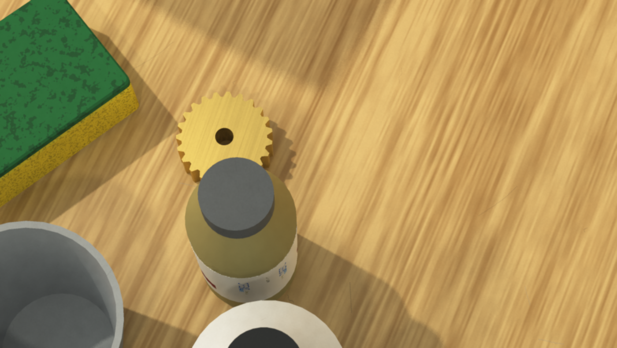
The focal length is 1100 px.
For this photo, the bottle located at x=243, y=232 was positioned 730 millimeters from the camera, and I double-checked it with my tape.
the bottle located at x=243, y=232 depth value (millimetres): 730
